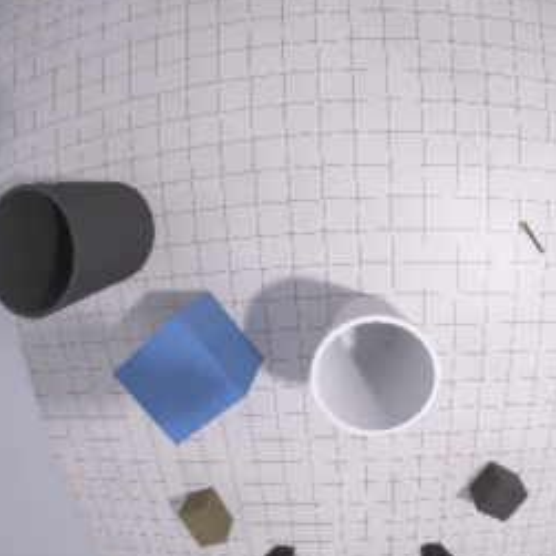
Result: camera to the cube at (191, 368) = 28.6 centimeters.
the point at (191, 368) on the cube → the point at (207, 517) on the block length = 16.3 centimeters
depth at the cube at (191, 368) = 28.6 centimeters
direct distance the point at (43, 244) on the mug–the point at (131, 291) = 8.5 centimeters
